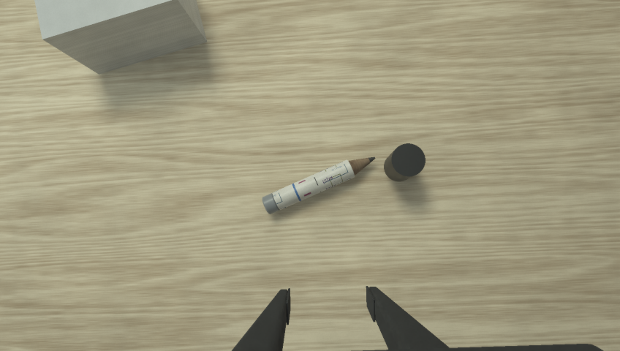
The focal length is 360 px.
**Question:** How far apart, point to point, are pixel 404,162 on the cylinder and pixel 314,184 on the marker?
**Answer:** 0.077 metres

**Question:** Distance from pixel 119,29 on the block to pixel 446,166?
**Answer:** 0.299 metres

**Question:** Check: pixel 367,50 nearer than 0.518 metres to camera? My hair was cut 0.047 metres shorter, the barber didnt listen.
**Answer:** Yes

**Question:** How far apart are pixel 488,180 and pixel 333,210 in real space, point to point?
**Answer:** 0.139 metres

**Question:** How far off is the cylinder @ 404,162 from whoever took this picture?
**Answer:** 0.28 metres

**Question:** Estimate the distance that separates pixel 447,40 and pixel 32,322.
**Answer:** 0.457 metres

